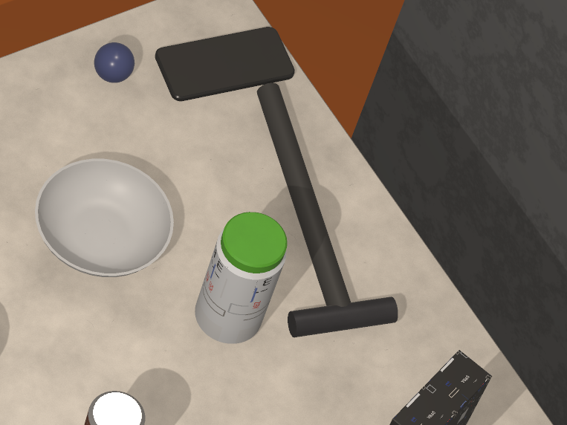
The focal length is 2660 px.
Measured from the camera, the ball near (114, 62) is 2.79 meters away.
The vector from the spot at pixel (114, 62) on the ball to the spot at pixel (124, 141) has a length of 0.08 meters.
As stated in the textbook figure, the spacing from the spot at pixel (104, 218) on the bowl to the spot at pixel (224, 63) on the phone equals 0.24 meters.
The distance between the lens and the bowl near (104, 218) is 2.67 meters.
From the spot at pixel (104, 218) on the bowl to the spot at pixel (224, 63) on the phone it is 0.24 meters.
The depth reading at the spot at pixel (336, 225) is 2.73 meters.
